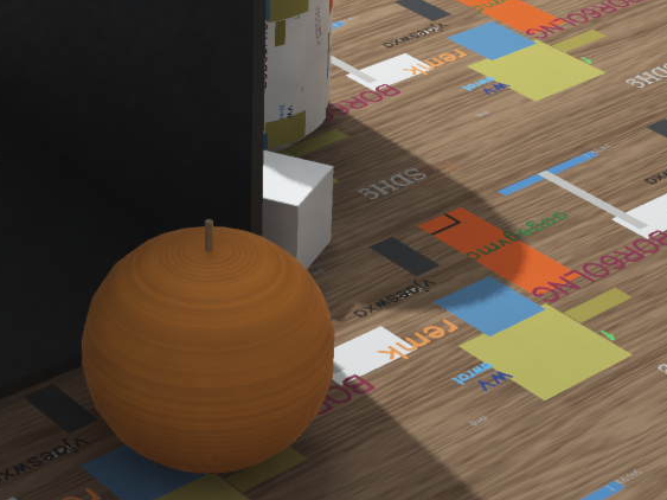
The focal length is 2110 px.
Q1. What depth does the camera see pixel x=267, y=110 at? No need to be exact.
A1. 0.84 metres from the camera.

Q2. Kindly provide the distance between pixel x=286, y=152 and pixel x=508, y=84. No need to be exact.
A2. The distance is about 0.12 metres.

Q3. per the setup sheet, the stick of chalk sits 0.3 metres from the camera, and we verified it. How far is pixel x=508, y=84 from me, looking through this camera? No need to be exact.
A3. The camera is 0.92 metres from pixel x=508, y=84.

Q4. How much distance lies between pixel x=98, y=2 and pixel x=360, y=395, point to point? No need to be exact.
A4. Around 0.18 metres.

